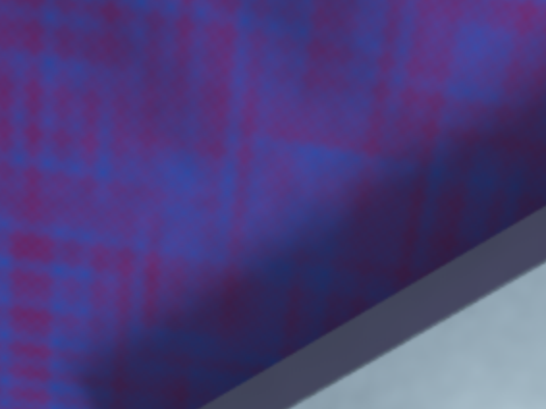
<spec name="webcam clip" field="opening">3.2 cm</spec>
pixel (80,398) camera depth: 16.6 cm
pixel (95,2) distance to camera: 14.8 cm
